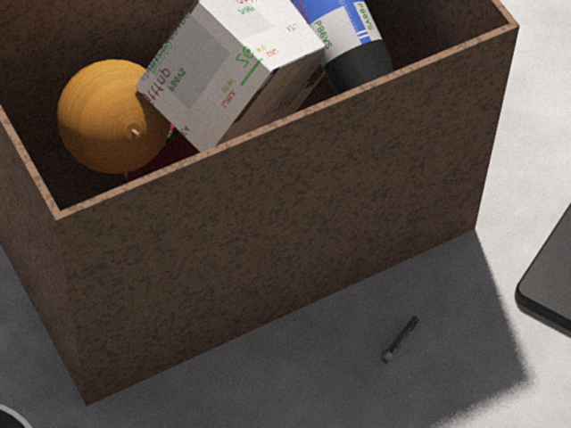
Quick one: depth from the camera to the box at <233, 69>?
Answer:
approx. 1002 millimetres
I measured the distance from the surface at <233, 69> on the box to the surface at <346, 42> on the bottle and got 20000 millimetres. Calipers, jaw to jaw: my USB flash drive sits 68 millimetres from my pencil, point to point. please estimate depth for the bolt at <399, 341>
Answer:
approx. 1101 millimetres
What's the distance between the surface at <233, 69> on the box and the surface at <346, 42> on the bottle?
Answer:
That 20000 millimetres doesn't fit this picture. I'd estimate 84 millimetres.
